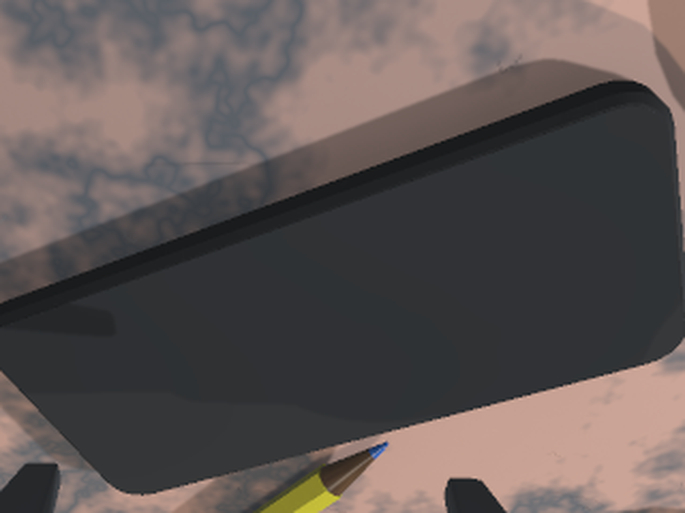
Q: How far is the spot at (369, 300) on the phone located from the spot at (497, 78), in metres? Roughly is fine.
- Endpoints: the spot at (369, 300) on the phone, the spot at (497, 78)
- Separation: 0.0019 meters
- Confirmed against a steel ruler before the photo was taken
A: I think there's been a mix-up: it looks like 0.05 meters, not 0.0019 meters.
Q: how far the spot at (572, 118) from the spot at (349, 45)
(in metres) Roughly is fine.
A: About 0.04 meters
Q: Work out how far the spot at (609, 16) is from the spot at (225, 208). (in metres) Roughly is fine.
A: About 0.08 meters
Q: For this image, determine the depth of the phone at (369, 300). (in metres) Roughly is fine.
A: About 0.16 meters
